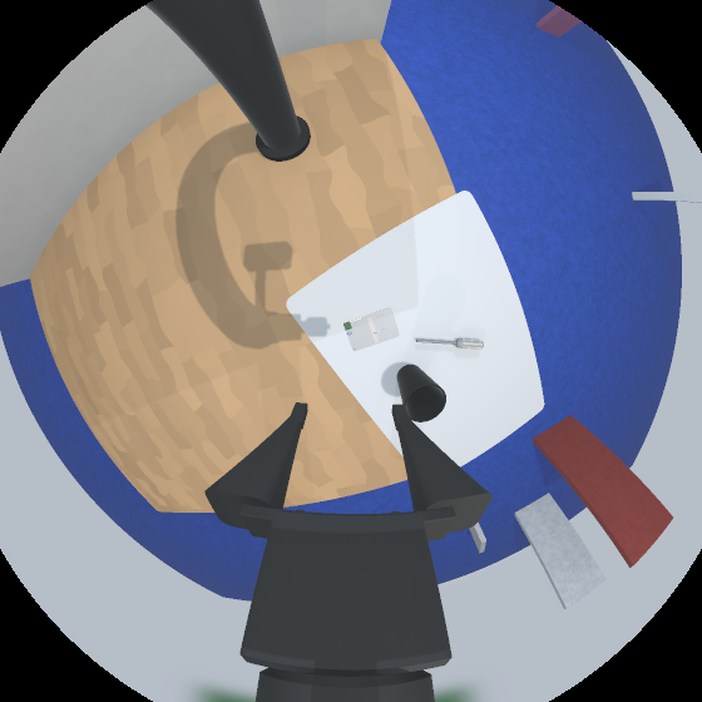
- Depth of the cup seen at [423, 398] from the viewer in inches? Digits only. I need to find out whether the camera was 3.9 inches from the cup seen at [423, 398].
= 16.8
